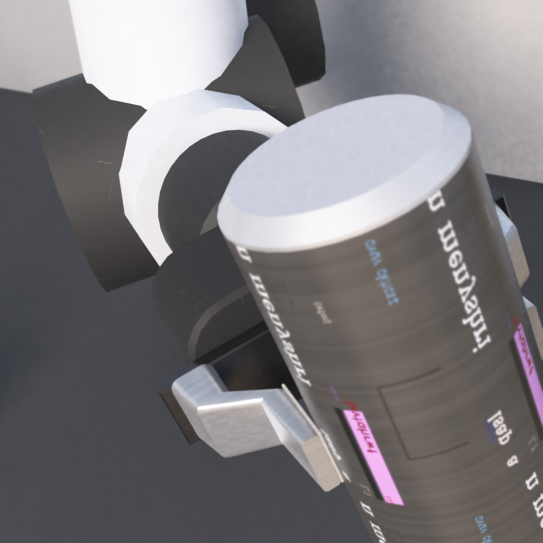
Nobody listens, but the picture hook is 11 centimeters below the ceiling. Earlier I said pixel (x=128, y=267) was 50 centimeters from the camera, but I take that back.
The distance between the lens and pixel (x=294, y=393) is 25.9 centimeters.
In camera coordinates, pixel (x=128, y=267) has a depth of 37.8 centimeters.
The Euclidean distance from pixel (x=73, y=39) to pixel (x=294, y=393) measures 80.5 centimeters.
